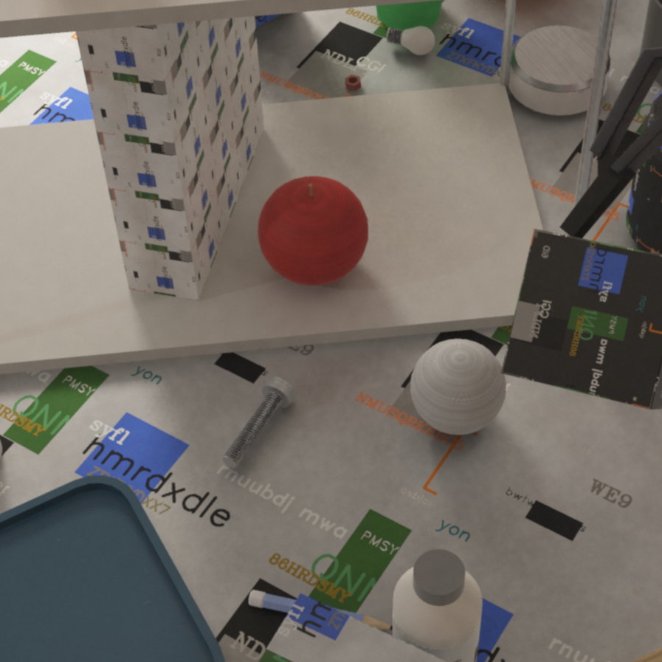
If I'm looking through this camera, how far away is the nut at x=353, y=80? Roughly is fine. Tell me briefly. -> The depth of the nut at x=353, y=80 is 1.27 m.
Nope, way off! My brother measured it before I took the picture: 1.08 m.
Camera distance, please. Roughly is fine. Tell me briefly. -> The camera sees the nut at x=353, y=80 at a depth of 1.08 m.
